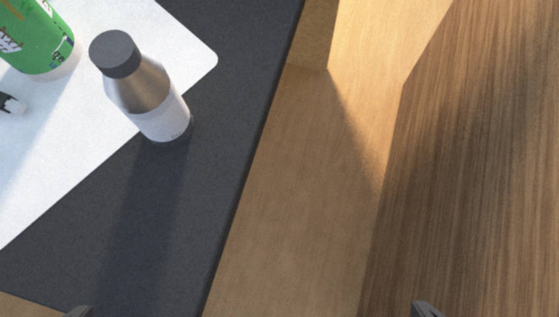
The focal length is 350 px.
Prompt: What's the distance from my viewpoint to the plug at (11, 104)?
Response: 13.5 inches

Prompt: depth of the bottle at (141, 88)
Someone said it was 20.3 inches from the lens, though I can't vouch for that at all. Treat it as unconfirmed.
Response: 9.9 inches

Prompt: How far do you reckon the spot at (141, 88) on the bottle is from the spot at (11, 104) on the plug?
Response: 7.4 inches

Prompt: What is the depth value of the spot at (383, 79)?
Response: 46.8 inches

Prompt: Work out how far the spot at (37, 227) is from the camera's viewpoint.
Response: 12.5 inches

